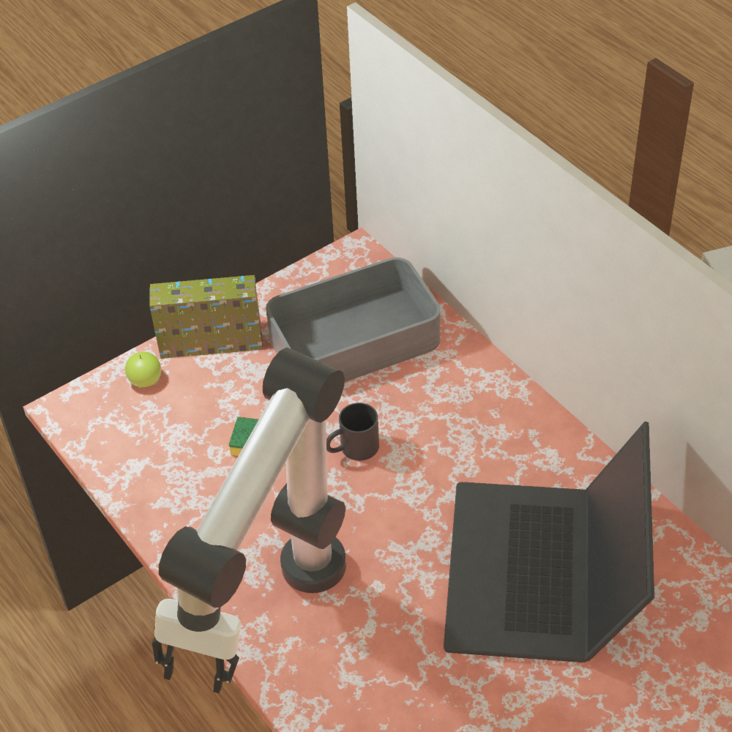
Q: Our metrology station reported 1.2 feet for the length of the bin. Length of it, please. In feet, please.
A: 1.2 feet.
